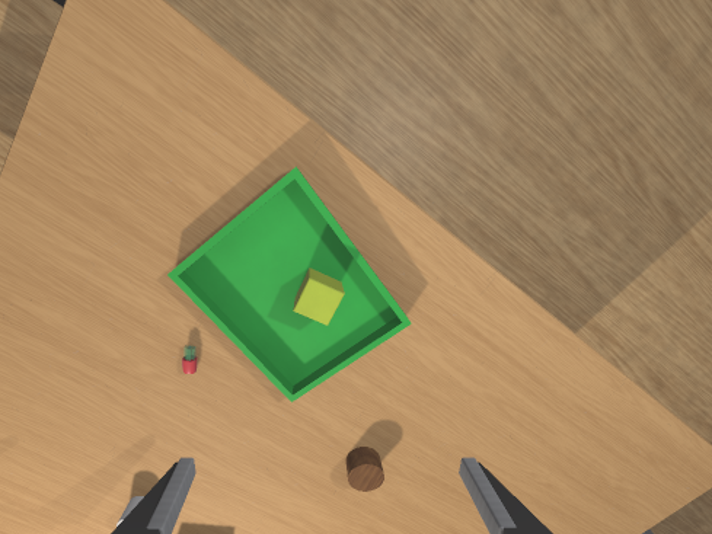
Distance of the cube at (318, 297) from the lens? approximately 32.5cm
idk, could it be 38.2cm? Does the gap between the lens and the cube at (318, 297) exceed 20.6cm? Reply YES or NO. YES
